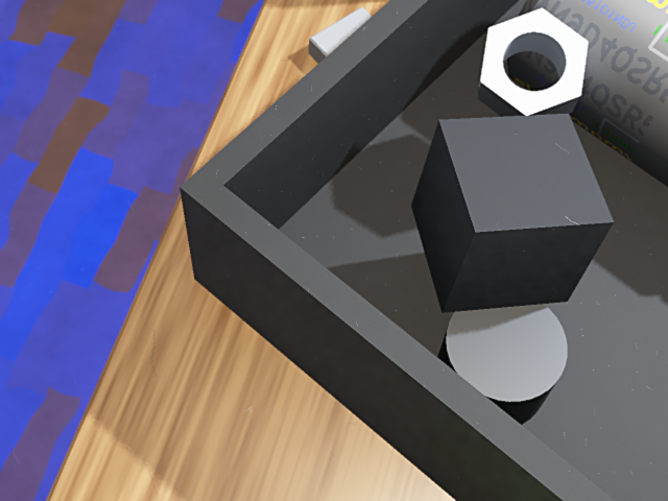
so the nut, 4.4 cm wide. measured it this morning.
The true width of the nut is 4.4 cm.
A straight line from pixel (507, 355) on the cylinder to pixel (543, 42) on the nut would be 14.4 cm long.
